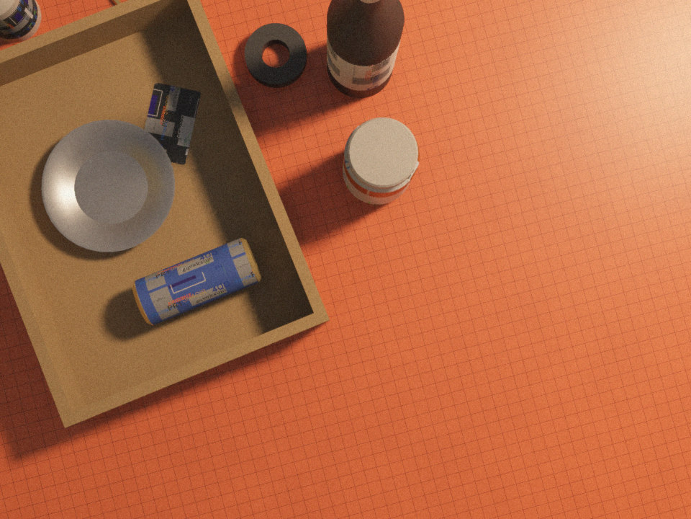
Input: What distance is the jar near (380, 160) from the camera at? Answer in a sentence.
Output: The camera sees the jar near (380, 160) at a depth of 109 cm.
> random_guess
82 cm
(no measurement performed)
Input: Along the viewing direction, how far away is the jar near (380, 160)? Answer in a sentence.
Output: In camera coordinates, the jar near (380, 160) has a depth of 109 cm.
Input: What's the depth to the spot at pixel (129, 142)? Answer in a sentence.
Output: The distance between the lens and the spot at pixel (129, 142) is 120 cm.
